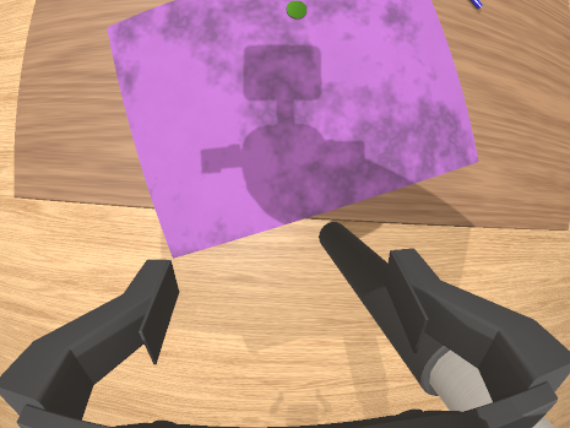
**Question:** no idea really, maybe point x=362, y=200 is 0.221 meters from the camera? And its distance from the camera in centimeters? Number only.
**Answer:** 30.6

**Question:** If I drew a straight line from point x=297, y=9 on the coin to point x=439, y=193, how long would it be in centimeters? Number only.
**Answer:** 23

